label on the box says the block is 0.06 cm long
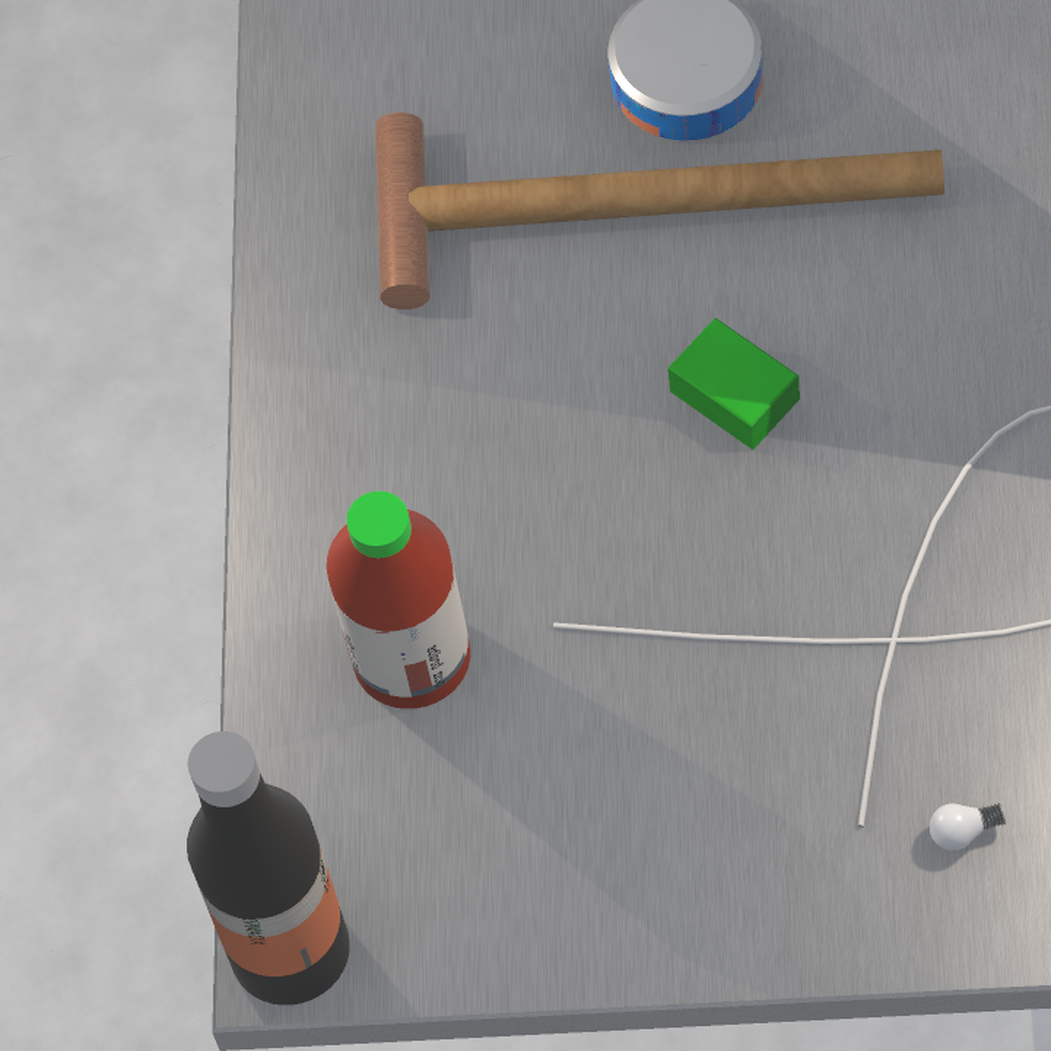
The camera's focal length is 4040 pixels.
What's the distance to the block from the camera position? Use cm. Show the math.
0.06 cm can't be right, so I'll go by the picture.
Actual size ≈ 6.3 cm
Endpoints: (685, 348), (781, 417)
Apparent size = √((781 - 685)² + (417 - 348)²) = 118 px
Distance from the camera = focal length · actual size / apparent size = 4040 · 6.3 / 118 = 215.7 cm
